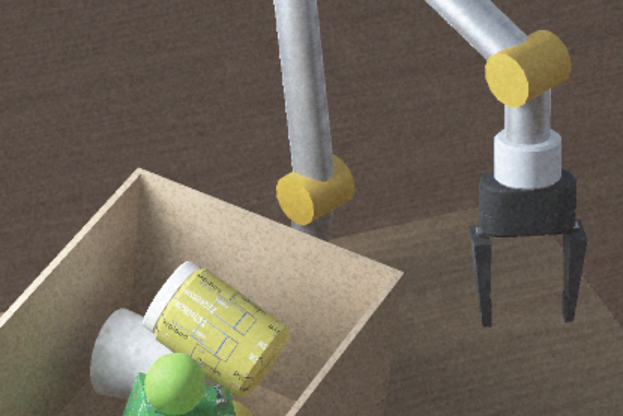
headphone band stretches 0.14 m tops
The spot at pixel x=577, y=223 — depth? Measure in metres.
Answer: Depth: 3 m.
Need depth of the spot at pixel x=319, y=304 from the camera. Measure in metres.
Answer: The camera is 3.07 m from the spot at pixel x=319, y=304.
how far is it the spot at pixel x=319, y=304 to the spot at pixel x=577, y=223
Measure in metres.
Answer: I'd say 0.27 m.
